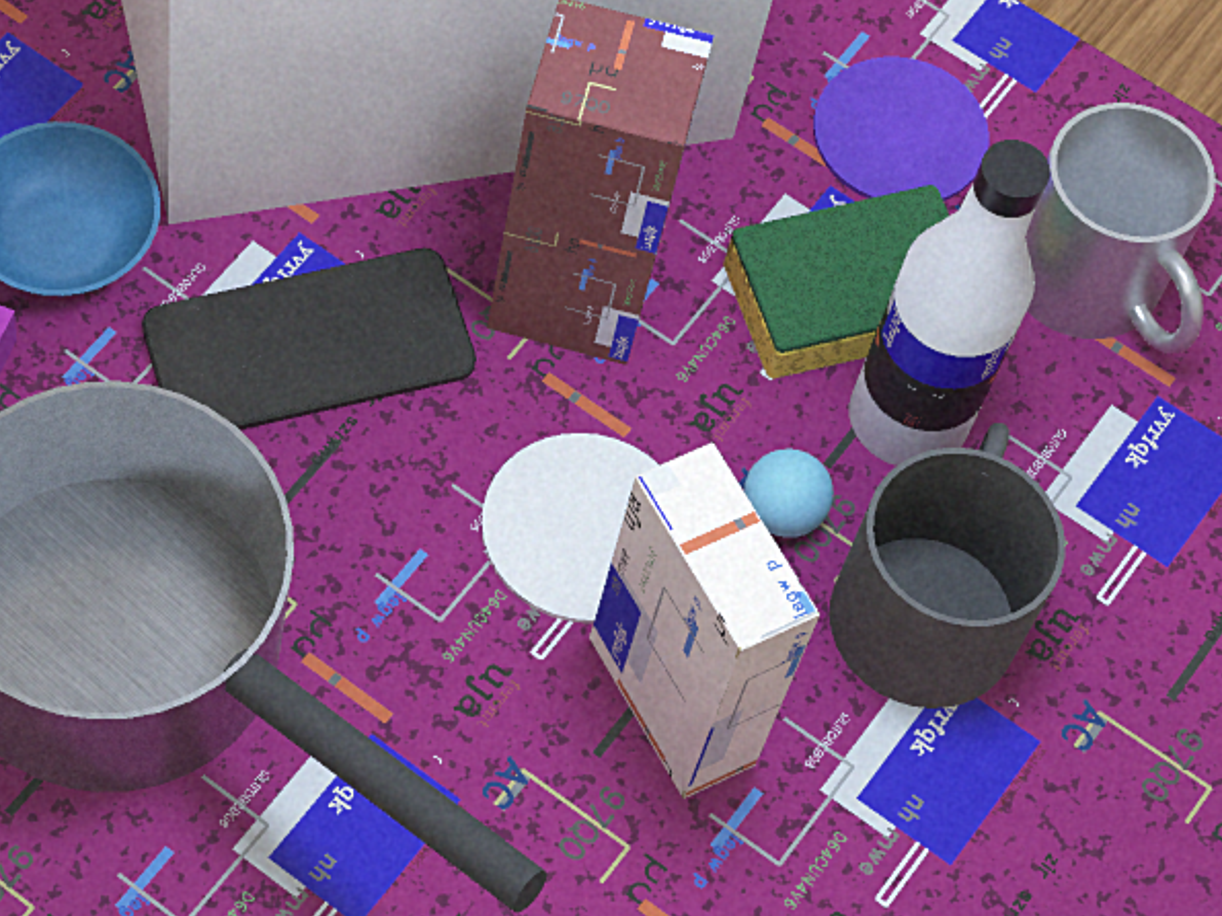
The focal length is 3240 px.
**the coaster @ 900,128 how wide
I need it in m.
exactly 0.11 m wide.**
Measured across, the coaster @ 900,128 comes to 0.11 m.

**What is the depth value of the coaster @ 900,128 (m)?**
The camera is separated from the coaster @ 900,128 by 2.07 m.

